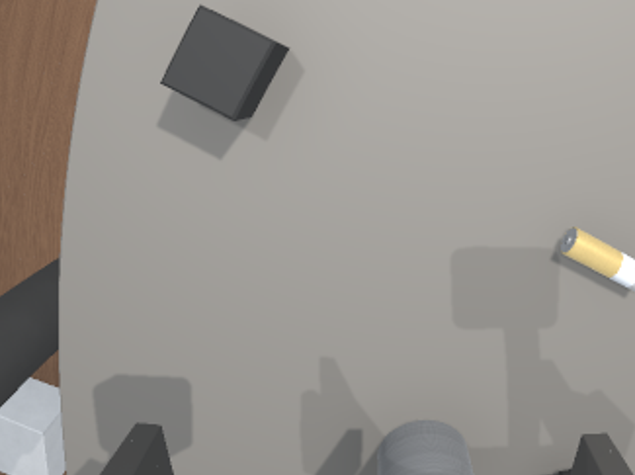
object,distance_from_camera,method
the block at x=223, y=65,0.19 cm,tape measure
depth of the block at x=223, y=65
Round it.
About 0.19 m, going by the photo. Is 0.19 cm a typo?

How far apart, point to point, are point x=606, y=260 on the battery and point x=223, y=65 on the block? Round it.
approximately 0.19 m

